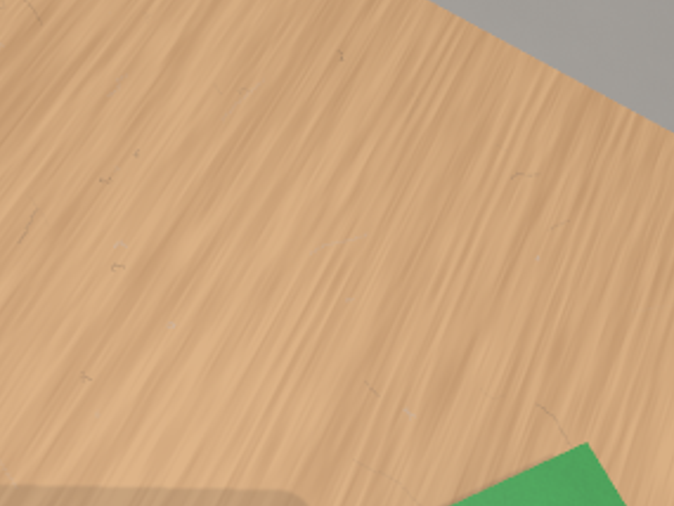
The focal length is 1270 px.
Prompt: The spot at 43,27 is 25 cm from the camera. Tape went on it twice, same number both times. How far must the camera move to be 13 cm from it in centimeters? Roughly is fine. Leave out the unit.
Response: 12

